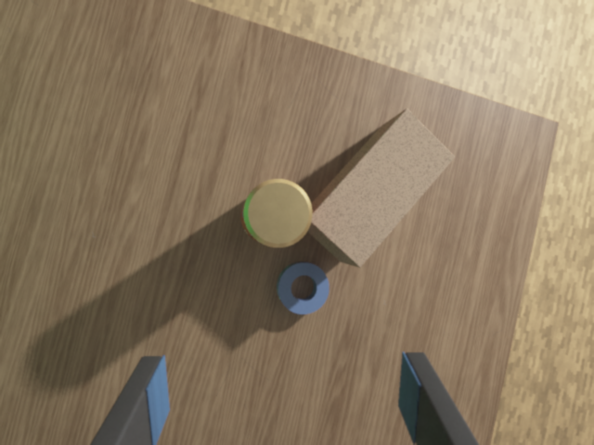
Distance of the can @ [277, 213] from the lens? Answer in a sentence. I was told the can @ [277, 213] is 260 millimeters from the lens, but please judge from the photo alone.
Relative to the camera, the can @ [277, 213] sits at a depth of 380 millimeters.
